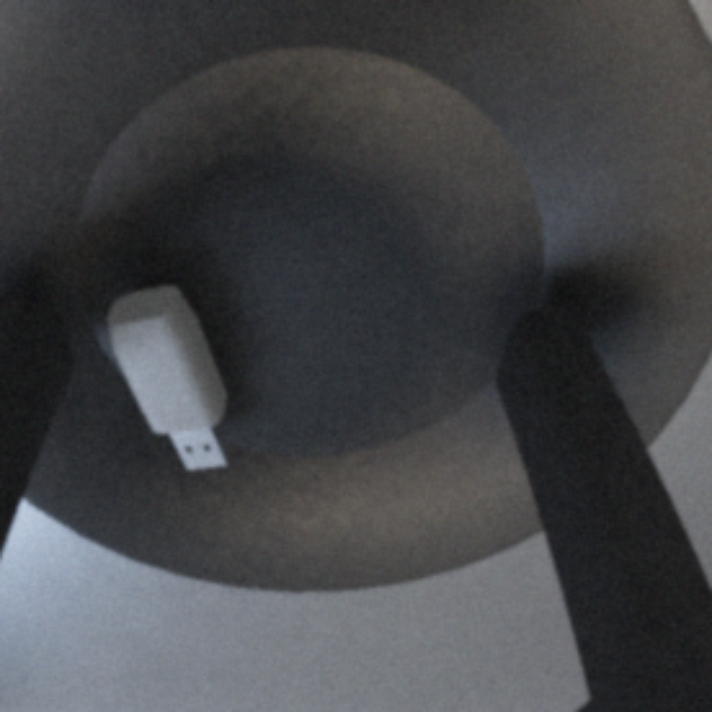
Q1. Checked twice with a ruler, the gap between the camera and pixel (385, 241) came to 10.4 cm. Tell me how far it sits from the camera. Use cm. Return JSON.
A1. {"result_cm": 10.4}

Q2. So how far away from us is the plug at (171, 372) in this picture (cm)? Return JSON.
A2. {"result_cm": 10.3}

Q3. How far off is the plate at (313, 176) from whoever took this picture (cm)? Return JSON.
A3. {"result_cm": 9.6}

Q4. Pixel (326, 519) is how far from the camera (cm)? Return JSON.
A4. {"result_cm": 13.9}

